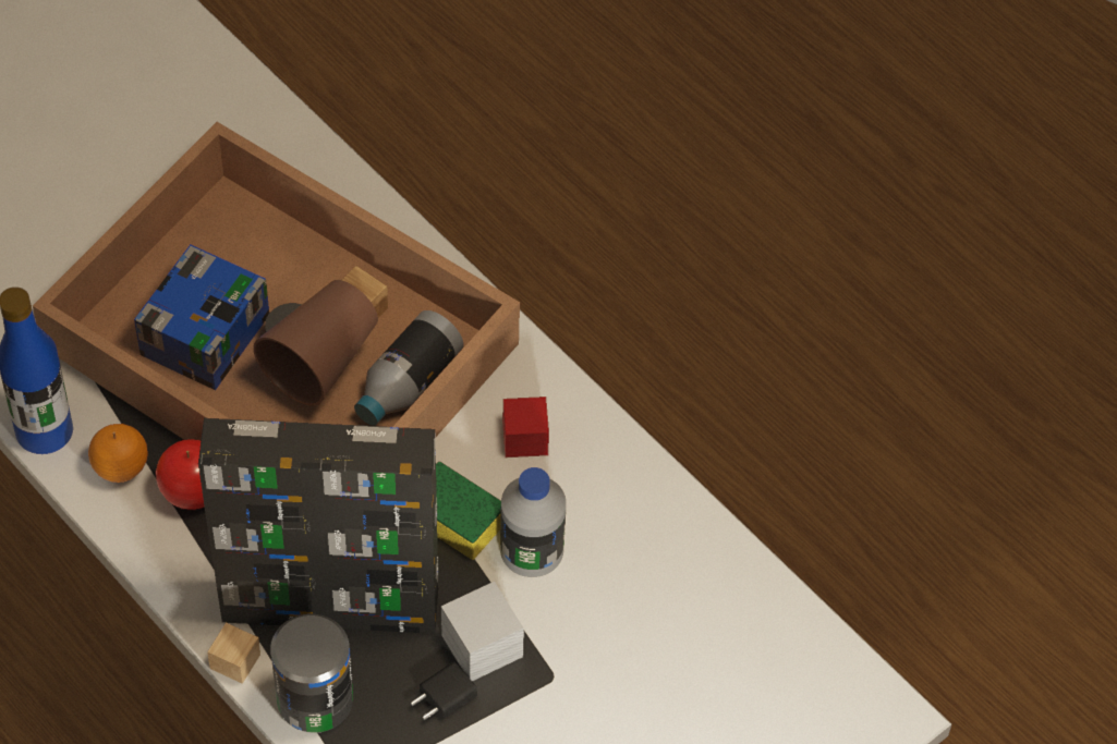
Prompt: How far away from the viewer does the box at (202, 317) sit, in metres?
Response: Maybe 2.94 m.

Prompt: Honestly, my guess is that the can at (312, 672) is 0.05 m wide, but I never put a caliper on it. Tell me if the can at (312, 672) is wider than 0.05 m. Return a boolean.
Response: true

